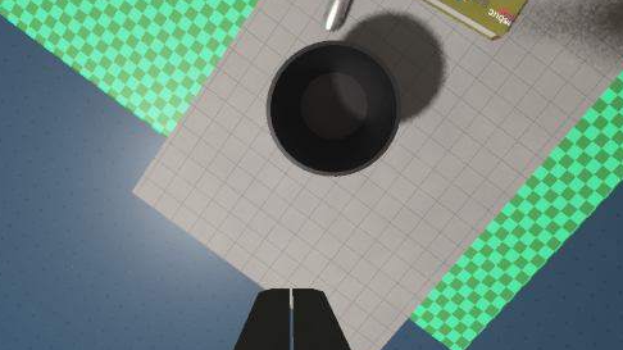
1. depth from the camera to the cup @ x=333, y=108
42.7 cm
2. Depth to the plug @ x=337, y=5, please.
40.2 cm
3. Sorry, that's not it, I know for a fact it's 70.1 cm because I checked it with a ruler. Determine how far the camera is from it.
70.1 cm
